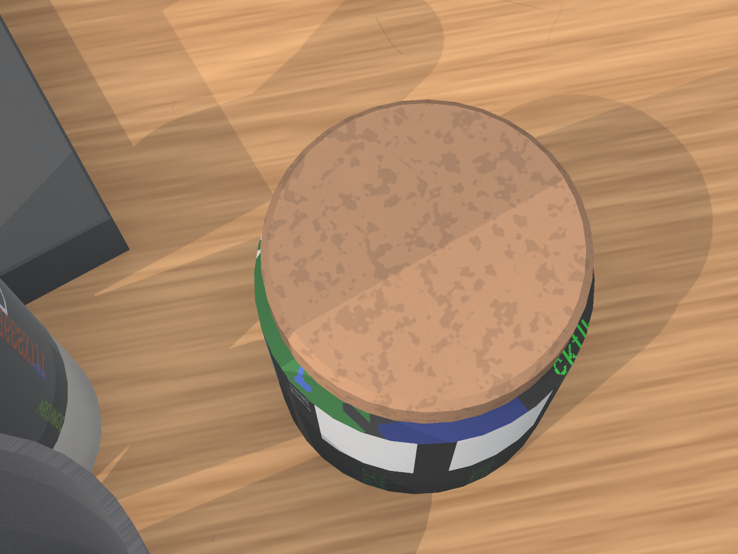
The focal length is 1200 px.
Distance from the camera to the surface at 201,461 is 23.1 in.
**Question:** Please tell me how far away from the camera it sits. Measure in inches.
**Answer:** 23.1

